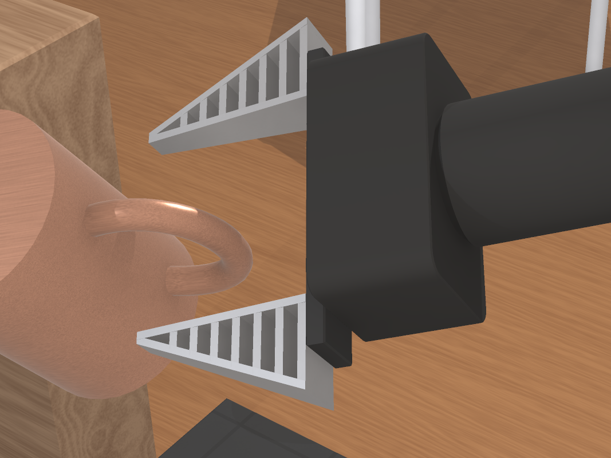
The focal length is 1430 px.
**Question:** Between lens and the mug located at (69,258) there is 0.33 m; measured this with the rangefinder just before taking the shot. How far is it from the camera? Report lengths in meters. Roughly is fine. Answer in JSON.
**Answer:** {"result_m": 0.33}

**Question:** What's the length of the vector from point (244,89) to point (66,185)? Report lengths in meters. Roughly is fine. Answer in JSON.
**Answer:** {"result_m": 0.05}

